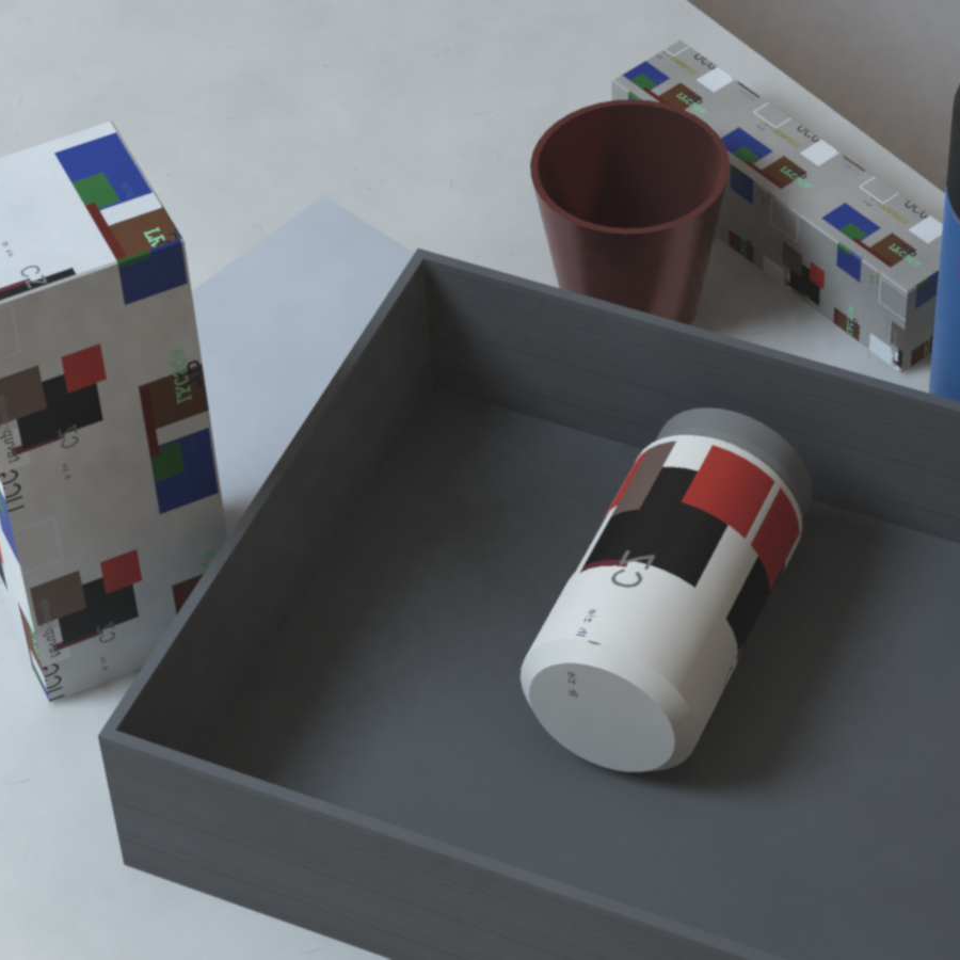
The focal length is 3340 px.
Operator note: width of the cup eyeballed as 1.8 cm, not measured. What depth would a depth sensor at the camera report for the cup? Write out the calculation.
Physical size: about 7.5 cm
Opposite edges: (532, 180), (717, 223)
Size in the image = sqrt((717 - 532)^2 + (223 - 180)^2) = 190 px
Distance from the camera = focal length * physical size / size in the image = 3340 * 7.5 / 190 = 131.8 cm
